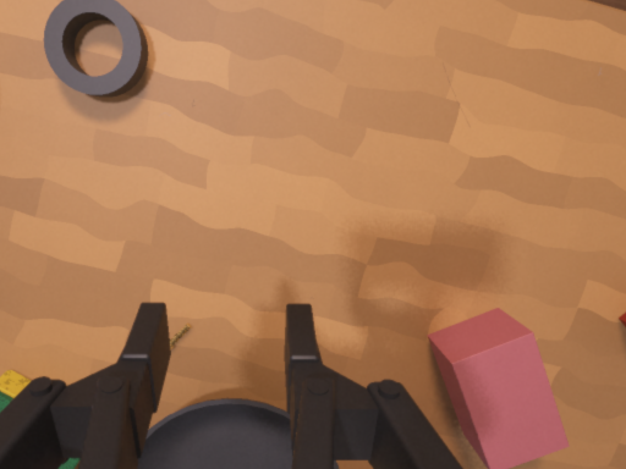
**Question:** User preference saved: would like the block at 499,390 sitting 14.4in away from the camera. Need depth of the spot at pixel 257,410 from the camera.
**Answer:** 12.6in

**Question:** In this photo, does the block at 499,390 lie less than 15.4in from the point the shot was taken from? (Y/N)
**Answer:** Y

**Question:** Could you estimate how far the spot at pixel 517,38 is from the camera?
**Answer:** 12.2in

